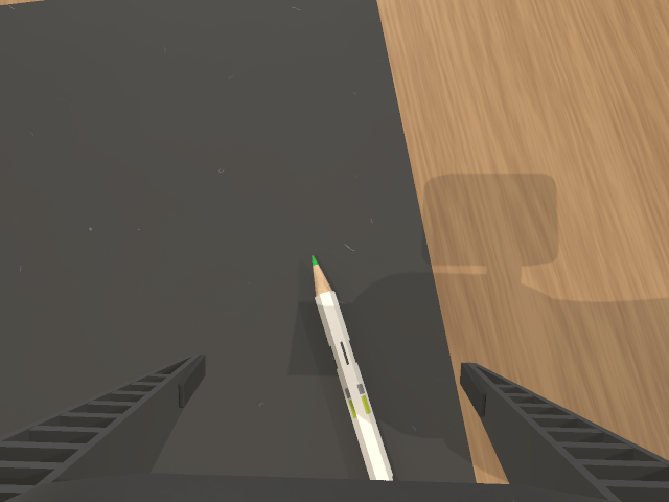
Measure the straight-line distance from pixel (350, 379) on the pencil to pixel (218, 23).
Roughly 8.7 in.
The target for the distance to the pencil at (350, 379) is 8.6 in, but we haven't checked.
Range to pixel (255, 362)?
Maybe 9.3 in.
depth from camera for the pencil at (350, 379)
Approximately 8.9 in.
